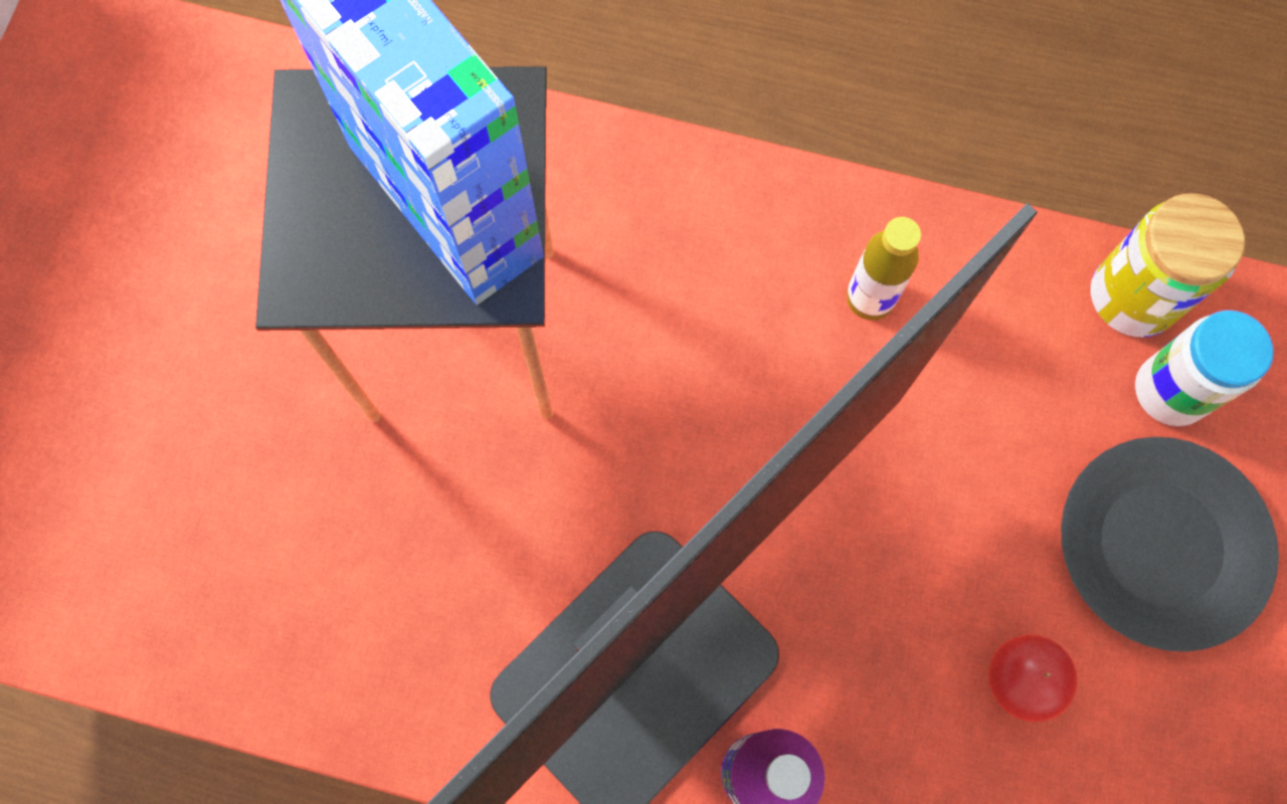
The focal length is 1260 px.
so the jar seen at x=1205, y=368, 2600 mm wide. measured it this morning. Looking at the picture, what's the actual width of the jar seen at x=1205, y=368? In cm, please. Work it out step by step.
2600 mm can't be right, so I'll go by the picture.
Depth ≈ 107.5 cm
Edges: (1181, 334), (1226, 402)
Size in pixels = sqrt((1226 - 1181)^2 + (402 - 334)^2) = 82 px
Real size = depth * size in pixels / focal length = 107.5 * 82 / 1260 = 7.0 cm
